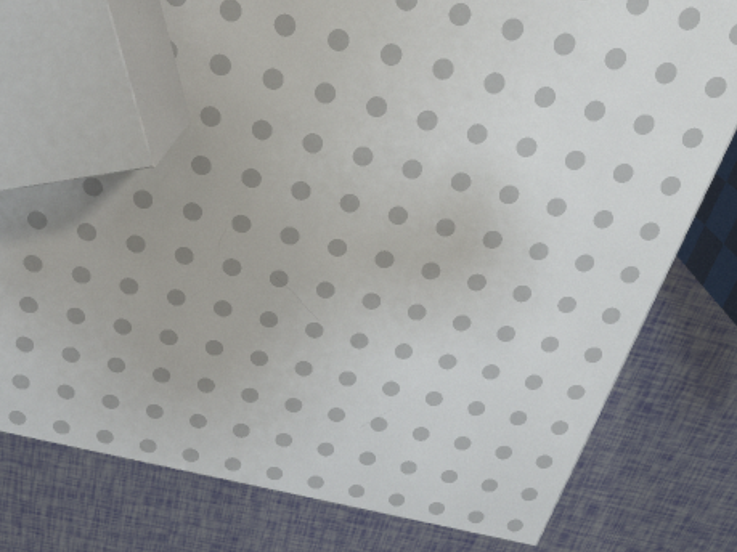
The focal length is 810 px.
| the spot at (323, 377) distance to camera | 34.6 centimetres |
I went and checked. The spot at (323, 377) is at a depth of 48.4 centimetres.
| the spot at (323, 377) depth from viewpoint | 48.4 centimetres |
